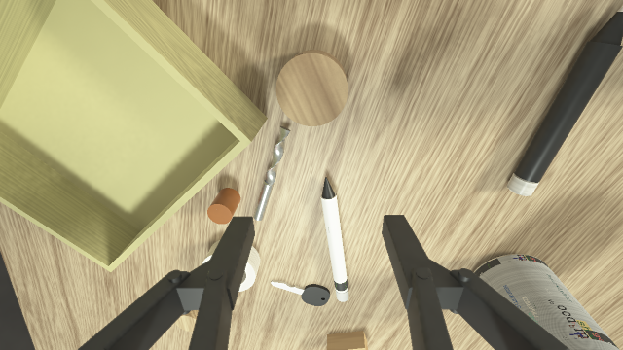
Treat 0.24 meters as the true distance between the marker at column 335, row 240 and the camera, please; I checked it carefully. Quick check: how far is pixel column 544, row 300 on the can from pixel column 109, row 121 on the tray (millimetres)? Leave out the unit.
340
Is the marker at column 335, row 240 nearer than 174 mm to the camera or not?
No.
